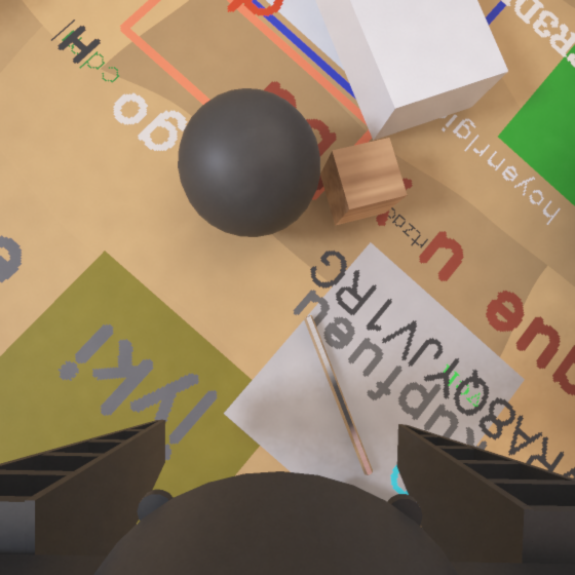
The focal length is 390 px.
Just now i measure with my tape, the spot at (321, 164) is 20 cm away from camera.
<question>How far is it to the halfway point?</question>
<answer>10 cm</answer>
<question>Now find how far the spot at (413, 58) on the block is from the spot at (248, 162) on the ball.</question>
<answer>~10.1 cm</answer>
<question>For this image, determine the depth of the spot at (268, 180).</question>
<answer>~14 cm</answer>
